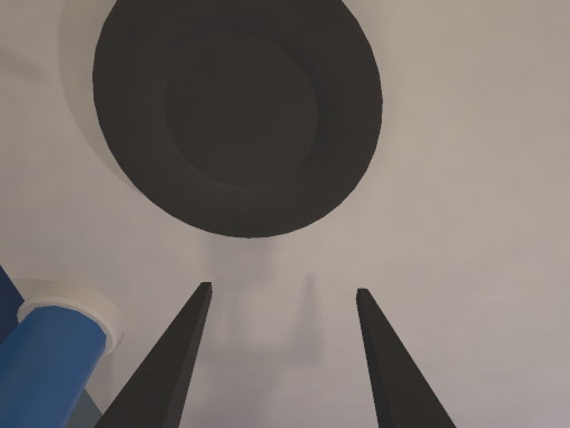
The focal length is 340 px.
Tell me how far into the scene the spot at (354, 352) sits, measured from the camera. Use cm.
34.9 centimeters

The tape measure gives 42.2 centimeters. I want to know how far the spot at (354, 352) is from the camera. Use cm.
42.2 centimeters

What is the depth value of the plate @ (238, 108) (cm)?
25.6 centimeters

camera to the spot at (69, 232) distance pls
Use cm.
33.5 centimeters

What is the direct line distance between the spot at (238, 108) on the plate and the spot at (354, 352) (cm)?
32.4 centimeters

